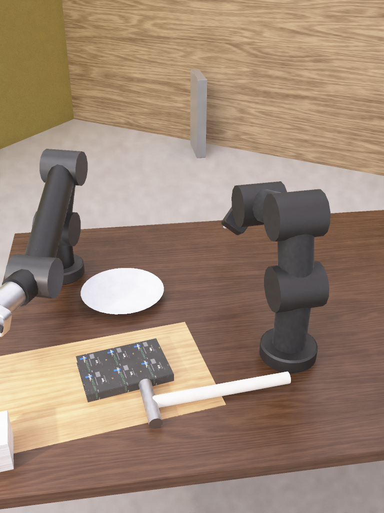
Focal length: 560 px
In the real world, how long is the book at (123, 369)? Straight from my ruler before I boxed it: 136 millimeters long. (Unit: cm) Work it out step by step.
Real size ≈ 13.6 cm (as stated)
There's nothing to calculate: the length is 13.6 cm.
